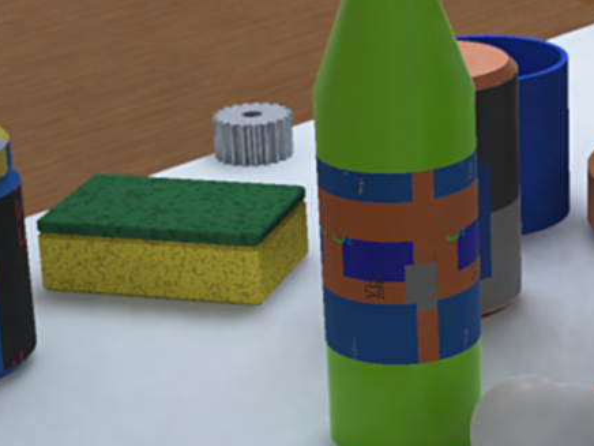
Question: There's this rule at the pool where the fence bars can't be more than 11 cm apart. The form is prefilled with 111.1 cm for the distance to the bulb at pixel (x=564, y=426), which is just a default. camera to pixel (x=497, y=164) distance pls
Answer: approximately 94.4 cm

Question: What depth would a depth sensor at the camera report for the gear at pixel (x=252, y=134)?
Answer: approximately 117.9 cm

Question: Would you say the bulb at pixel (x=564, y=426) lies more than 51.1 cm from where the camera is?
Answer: yes

